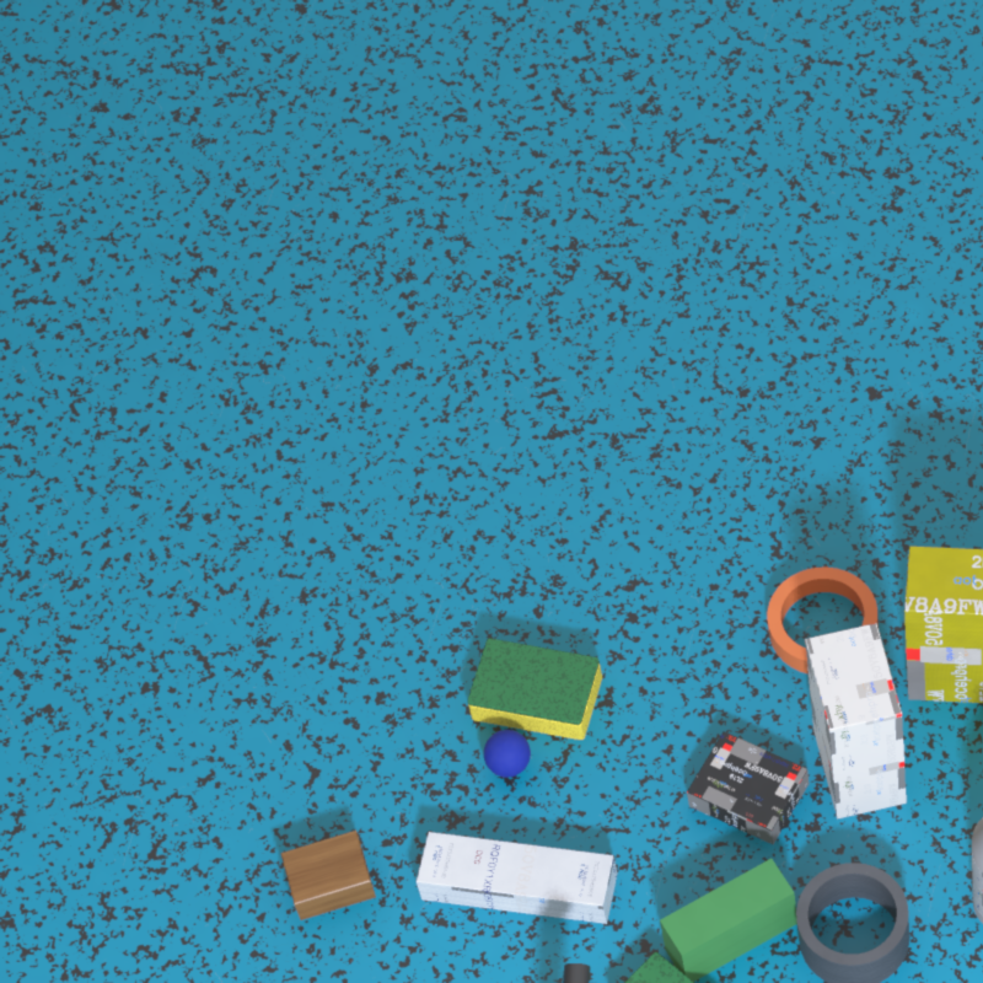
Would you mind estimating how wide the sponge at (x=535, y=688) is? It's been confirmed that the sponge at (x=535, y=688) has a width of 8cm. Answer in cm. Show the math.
Actual size = 8.0 cm (from the question)
Answer: 8.0 cm
